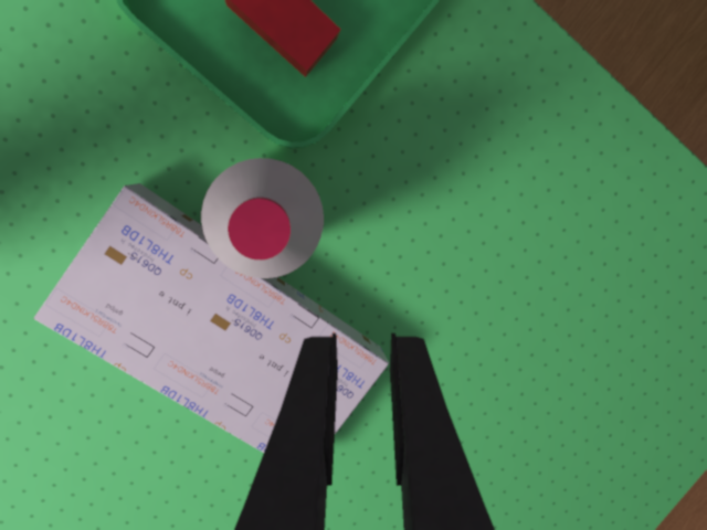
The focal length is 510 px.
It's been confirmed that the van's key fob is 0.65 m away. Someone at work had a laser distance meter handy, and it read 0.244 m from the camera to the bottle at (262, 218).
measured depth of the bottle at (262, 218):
0.244 m.
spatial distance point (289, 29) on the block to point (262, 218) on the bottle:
0.167 m.
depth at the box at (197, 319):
0.365 m.
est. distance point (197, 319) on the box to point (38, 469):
0.197 m.
